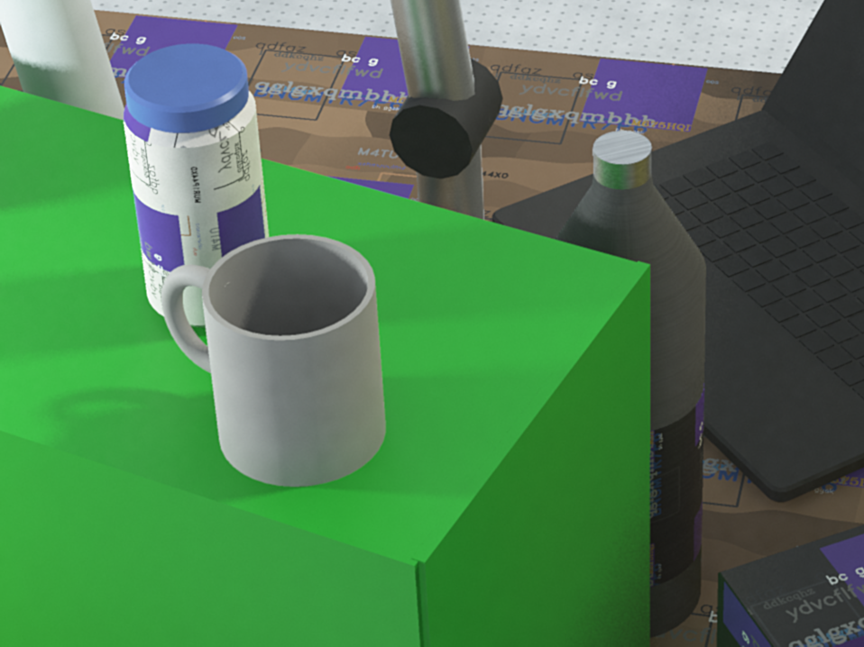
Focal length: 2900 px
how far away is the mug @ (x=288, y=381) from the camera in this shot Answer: 4.2 feet
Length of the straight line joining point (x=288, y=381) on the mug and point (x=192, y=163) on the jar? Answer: 0.4 feet
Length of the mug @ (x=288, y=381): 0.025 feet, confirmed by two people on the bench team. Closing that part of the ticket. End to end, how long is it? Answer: It looks closer to 0.4 feet, so I'd double-check that 0.025 feet.
